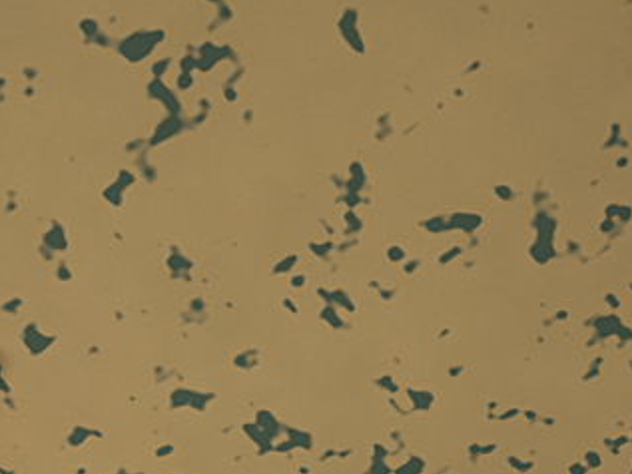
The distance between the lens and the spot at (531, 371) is 10.9 in.
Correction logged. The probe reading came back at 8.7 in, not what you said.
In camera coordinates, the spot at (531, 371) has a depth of 8.7 in.
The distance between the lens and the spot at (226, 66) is 7.4 in.
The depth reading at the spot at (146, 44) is 7.2 in.
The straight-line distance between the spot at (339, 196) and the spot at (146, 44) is 1.7 in.
